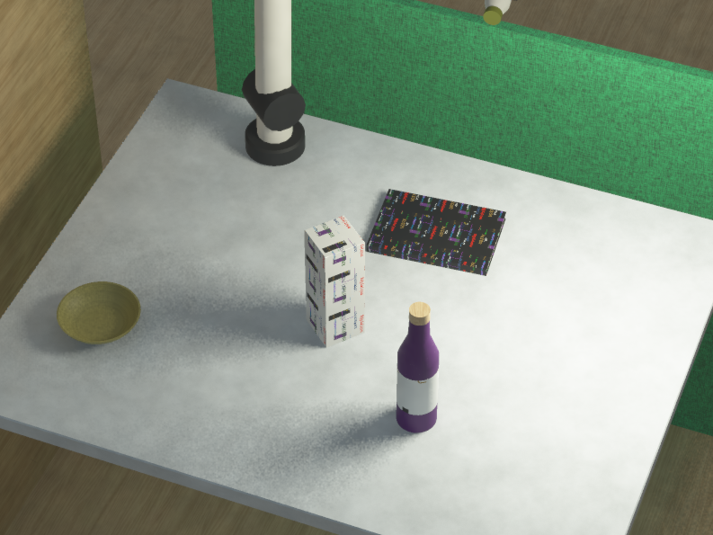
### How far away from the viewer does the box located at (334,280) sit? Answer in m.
~3.14 m

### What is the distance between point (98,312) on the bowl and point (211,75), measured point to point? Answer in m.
~1.65 m

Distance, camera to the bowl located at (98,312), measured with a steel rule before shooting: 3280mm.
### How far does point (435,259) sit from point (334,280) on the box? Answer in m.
~0.26 m

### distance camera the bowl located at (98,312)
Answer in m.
3.28 m

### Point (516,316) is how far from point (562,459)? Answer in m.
~0.29 m

